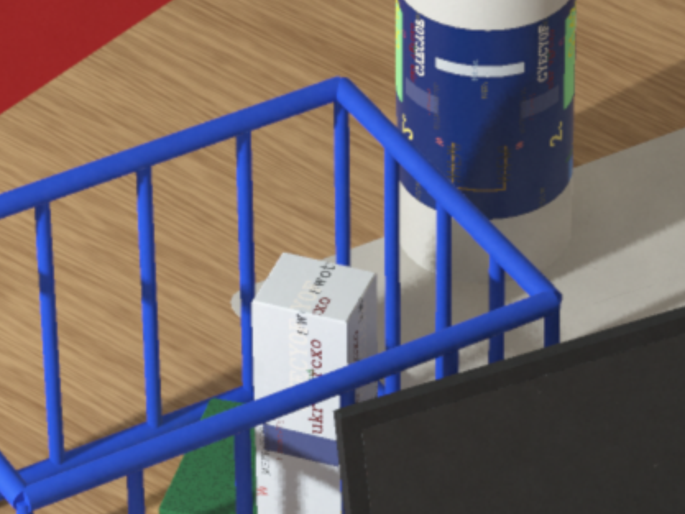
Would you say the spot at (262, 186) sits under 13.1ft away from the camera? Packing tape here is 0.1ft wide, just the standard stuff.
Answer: yes
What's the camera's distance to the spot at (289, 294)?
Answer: 7.3ft
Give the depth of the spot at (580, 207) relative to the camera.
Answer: 8.5ft
